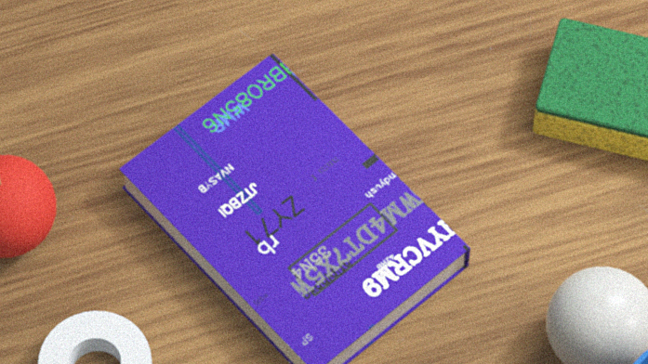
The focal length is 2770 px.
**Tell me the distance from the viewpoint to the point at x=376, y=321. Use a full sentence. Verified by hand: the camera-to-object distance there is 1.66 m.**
The scene depth at the point at x=376, y=321 is 1.66 m.

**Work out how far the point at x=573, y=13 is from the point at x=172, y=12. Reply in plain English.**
Straight-line distance, the point at x=573, y=13 to the point at x=172, y=12: 0.26 m.

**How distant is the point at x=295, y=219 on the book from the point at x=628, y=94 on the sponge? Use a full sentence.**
Taking depth into account, the point at x=628, y=94 on the sponge and the point at x=295, y=219 on the book are 0.22 m apart.

